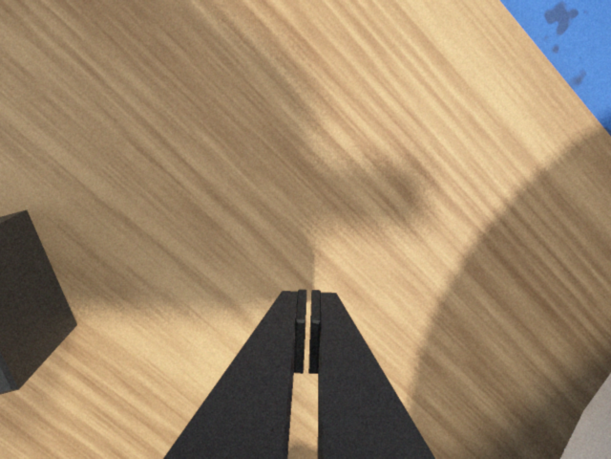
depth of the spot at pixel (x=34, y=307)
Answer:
134 millimetres
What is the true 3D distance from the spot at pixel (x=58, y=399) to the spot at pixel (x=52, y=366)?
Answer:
10 millimetres
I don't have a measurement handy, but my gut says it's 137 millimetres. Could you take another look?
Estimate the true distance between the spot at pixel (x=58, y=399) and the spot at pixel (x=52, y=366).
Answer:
10 millimetres
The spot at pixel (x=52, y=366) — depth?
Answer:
155 millimetres
